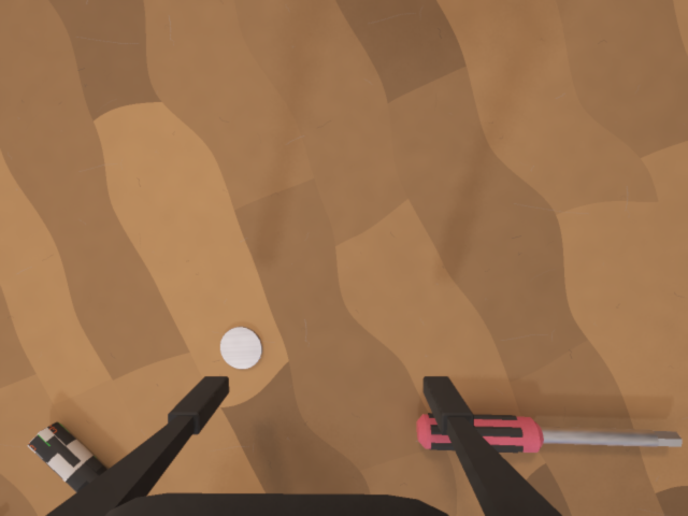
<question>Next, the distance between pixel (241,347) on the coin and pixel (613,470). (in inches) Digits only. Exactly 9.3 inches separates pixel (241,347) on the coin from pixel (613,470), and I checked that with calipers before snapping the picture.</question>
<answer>9.3</answer>
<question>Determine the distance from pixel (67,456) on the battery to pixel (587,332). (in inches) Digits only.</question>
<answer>12.9</answer>
